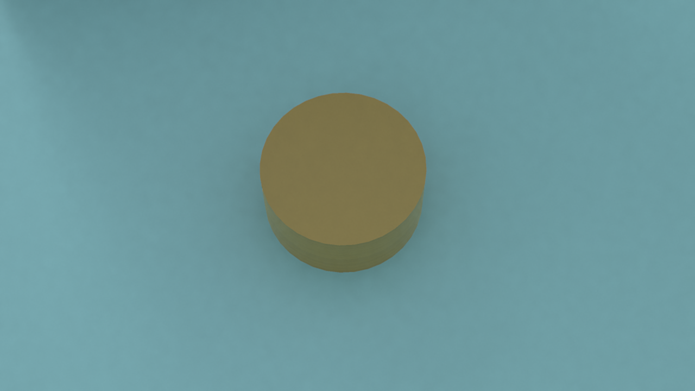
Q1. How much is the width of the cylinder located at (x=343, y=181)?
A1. 42 millimetres

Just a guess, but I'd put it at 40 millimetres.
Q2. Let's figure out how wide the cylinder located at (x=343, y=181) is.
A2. 42 millimetres

